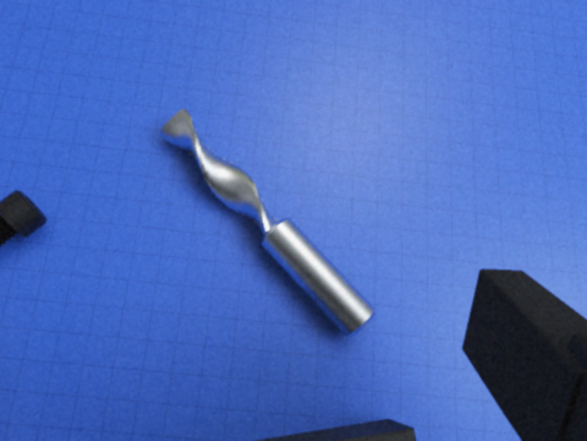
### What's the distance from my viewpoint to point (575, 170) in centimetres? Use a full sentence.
Seen from the camera, point (575, 170) lies at a depth of 16.7 cm.

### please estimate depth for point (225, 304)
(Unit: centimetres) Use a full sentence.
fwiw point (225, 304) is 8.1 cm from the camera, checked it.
Point (225, 304) has a depth from the camera of 8.1 cm.

